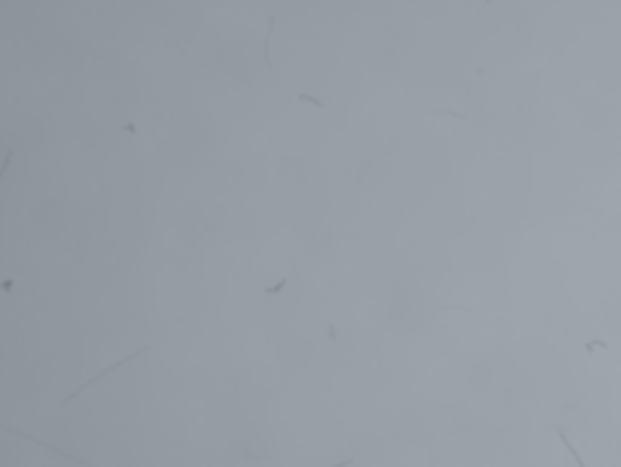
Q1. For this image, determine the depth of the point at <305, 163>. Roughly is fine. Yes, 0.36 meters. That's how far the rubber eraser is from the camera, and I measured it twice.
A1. Its depth is about 0.19 meters.

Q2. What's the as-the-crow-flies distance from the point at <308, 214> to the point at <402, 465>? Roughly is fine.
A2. The distance is about 0.06 meters.

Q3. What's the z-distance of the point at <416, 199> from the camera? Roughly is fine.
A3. It's roughly 0.2 meters from the lens.

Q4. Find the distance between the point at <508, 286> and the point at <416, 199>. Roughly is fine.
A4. About 0.03 meters.

